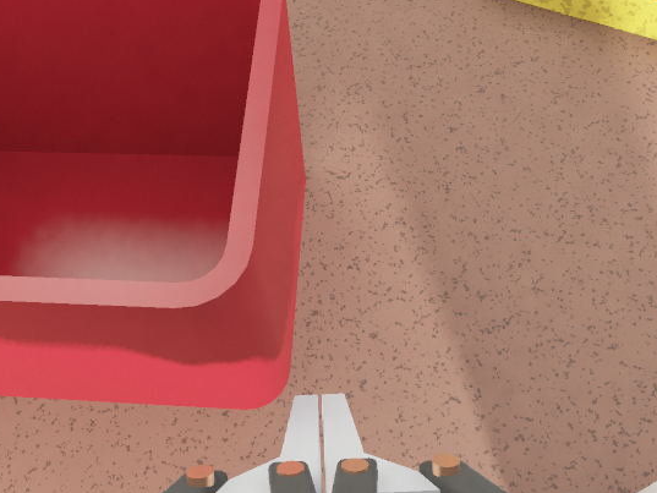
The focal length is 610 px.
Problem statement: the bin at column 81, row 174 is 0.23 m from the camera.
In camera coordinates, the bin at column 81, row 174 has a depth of 0.23 m.
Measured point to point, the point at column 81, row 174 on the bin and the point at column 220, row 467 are 0.123 m apart.
